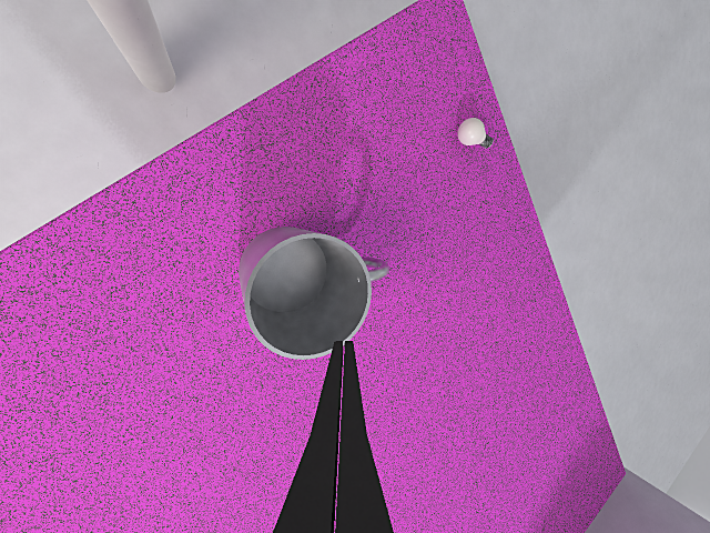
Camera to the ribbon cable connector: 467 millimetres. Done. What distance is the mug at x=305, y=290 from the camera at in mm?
301 millimetres
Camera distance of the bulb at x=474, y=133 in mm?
326 millimetres
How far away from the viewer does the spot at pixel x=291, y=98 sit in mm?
268 millimetres
